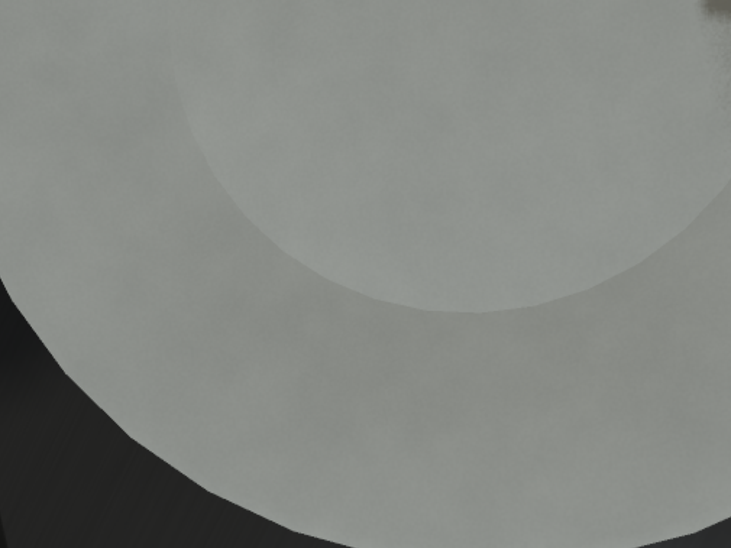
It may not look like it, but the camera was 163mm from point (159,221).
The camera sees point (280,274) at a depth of 162mm.
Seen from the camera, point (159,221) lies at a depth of 163mm.
